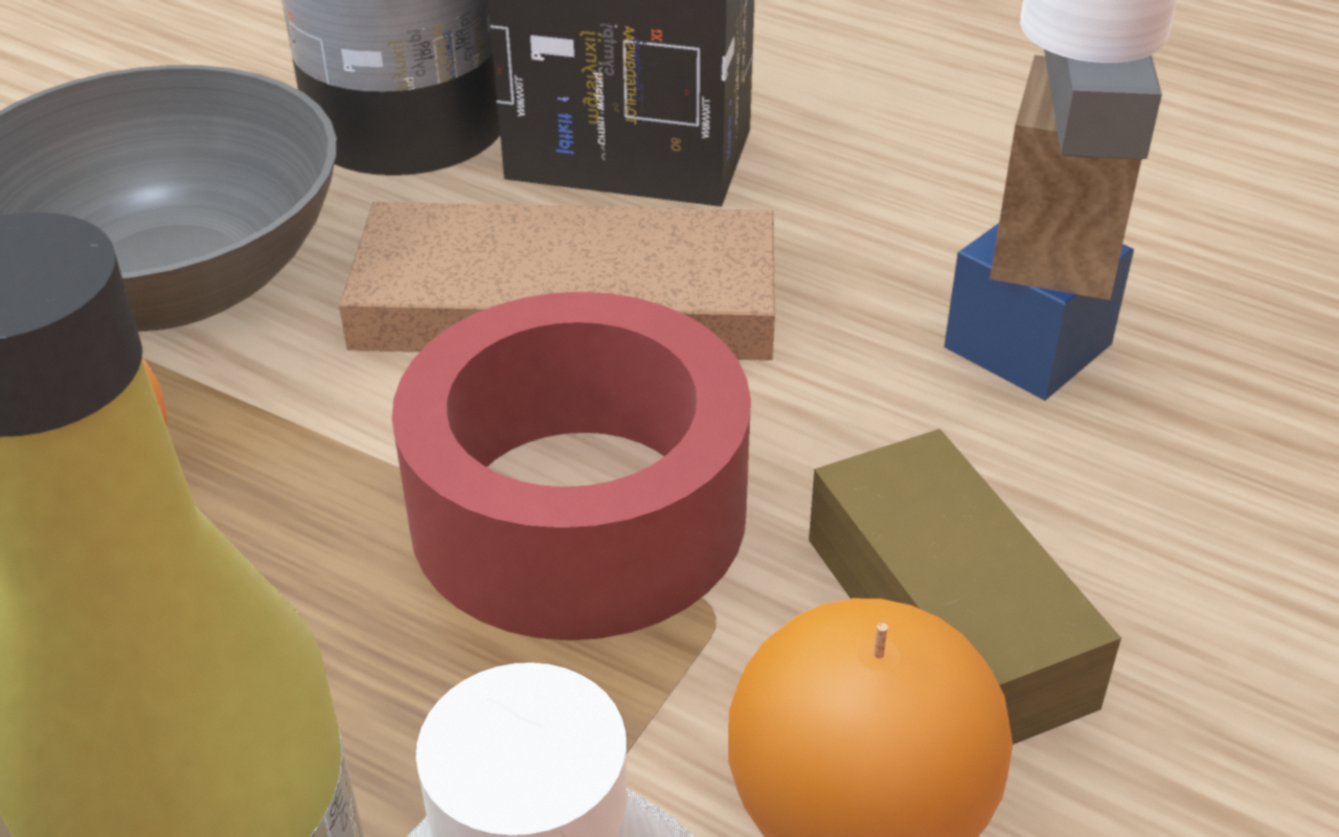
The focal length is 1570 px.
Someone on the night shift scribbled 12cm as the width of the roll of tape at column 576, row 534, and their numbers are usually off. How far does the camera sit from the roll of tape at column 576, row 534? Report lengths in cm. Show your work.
True size ≈ 10.2 cm
Edge pixels: (400, 466), (748, 466)
Size in pixels = 748 − 400 = 348 px
Distance = focal length × true size / size in pixels = 1570 × 10.2 / 348 = 46.0 cm
